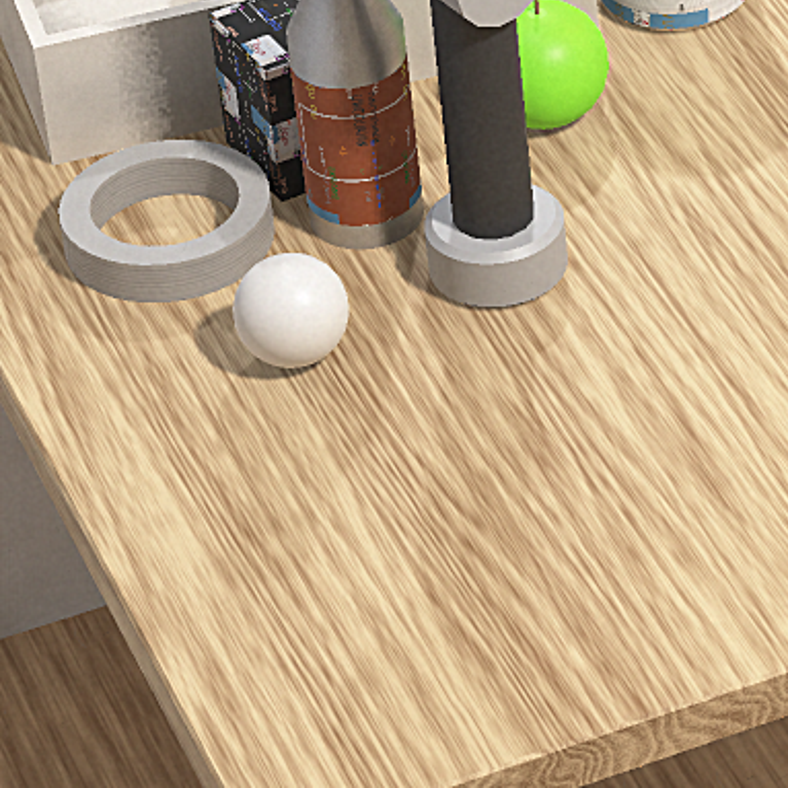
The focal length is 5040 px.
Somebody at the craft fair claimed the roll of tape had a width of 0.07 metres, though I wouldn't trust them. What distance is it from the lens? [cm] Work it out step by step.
Physical size ≈ 10.5 cm
Edge pixels: (61, 236), (269, 206)
Size in pixels = √((269 − 61)² + (236 − 206)²) = 210 px
Distance = focal length × physical size ÷ size in pixels = 5040 × 10.5 ÷ 210 = 252.0 cm
